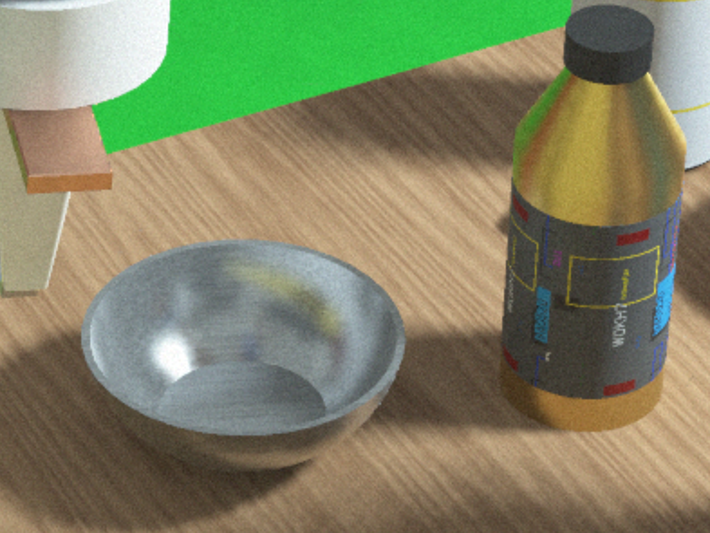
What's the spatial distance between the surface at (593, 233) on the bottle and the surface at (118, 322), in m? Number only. 0.18
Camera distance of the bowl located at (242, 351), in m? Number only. 1.32
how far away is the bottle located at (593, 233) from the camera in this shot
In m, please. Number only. 1.24
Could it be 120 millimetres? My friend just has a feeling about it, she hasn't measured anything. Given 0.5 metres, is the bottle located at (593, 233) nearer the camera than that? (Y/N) N
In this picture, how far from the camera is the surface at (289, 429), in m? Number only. 1.23
